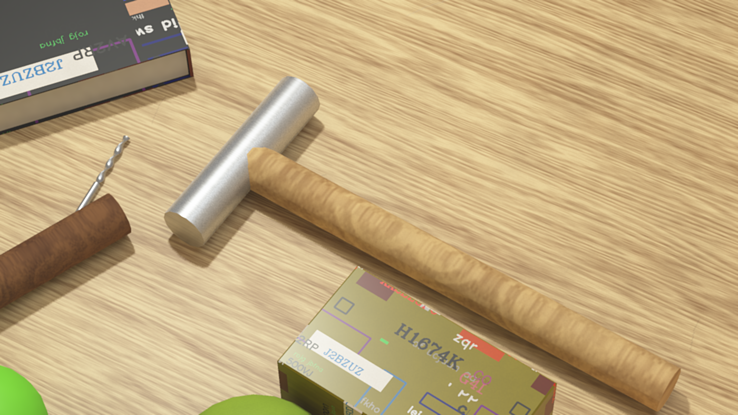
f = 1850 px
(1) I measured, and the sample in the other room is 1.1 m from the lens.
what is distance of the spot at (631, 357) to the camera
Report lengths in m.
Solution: 0.93 m
